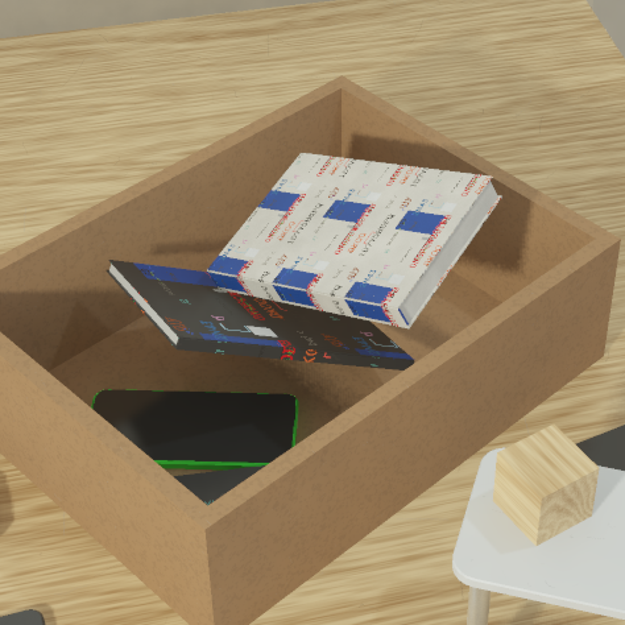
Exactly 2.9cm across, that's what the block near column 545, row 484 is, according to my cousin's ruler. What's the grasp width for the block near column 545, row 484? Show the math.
Real span = 2.9 cm, as given
So the width is 2.9 cm.
